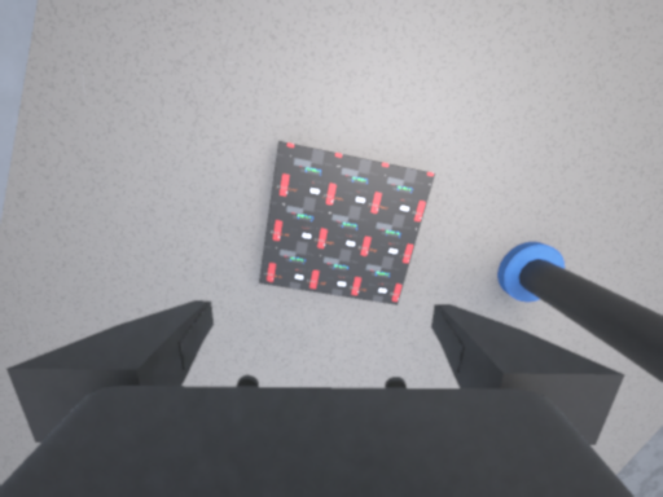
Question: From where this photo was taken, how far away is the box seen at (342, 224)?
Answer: Around 40.1cm.

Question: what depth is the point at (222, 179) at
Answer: Looks like 40.2cm.

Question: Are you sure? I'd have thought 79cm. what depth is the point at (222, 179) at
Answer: Around 40.2cm.

